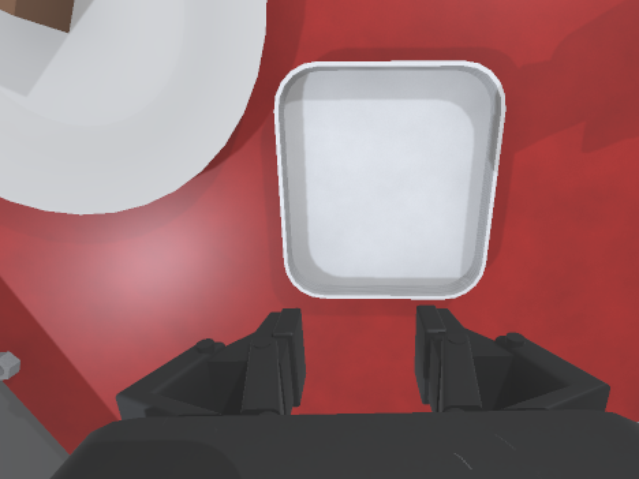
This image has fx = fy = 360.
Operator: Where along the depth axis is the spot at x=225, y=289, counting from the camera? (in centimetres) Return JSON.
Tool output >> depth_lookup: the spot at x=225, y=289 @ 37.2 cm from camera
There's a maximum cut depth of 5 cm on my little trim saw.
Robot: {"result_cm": 37.2}
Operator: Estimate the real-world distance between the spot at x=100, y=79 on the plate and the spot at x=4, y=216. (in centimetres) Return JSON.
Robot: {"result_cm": 17.2}
